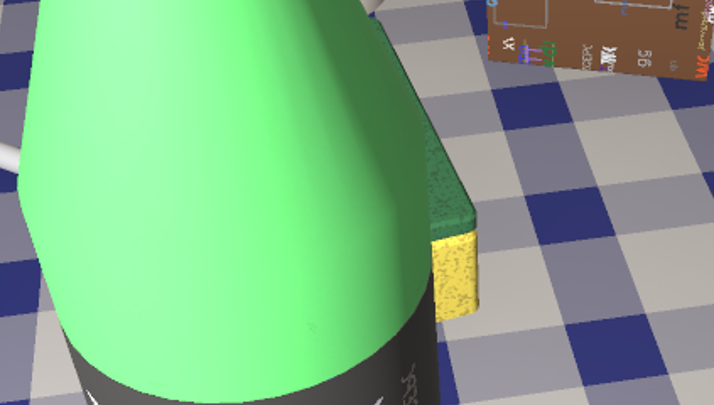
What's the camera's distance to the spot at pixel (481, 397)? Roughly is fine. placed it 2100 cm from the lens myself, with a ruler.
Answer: That 2100 cm doesn't fit this picture. I'd estimate 34 cm.
